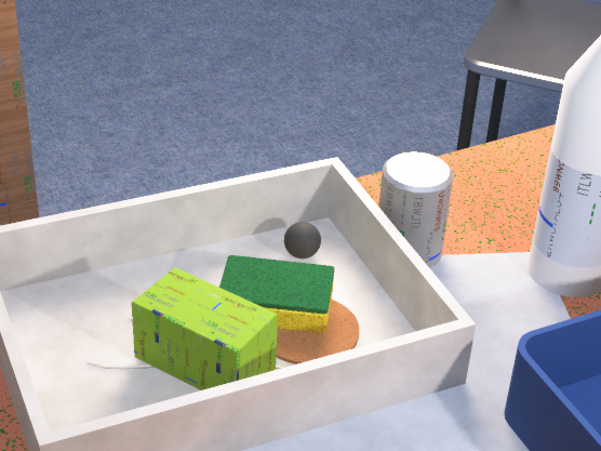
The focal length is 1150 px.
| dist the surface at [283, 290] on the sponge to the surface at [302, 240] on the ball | 9 cm. |
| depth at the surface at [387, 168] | 119 cm. |
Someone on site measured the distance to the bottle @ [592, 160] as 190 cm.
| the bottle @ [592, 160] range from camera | 190 cm. |
